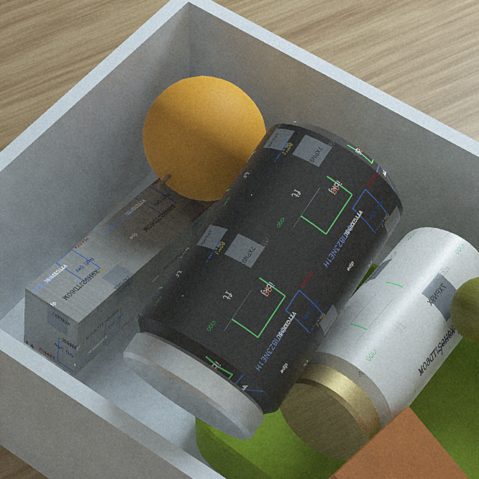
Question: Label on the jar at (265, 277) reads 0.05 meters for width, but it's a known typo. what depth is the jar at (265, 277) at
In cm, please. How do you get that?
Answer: Actual size ≈ 8.0 cm
Edges: (199, 230), (334, 321)
Size in the image = √((334 − 199)² + (321 − 230)²) = 163 px
Focal length ≈ 1340 px
Distance from the camera = focal length × actual size ÷ size in the image = 1340 × 8.0 ÷ 163 = 65.8 cm
